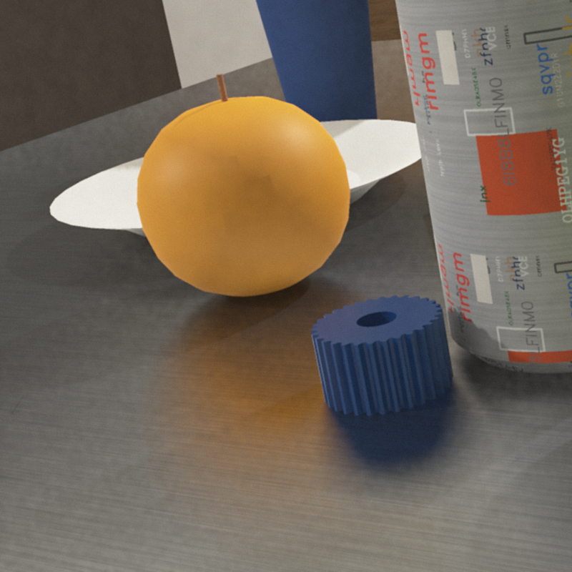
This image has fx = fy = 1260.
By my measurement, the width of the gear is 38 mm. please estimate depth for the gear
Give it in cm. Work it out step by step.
Actual size ≈ 3.8 cm (from the question)
Edge pixels: (318, 366), (447, 344)
Size in the image = sqrt((447 - 318)^2 + (366 - 344)^2) = 131 px
Depth = focal length * actual size / size in the image = 1260 * 3.8 / 131 = 36.5 cm
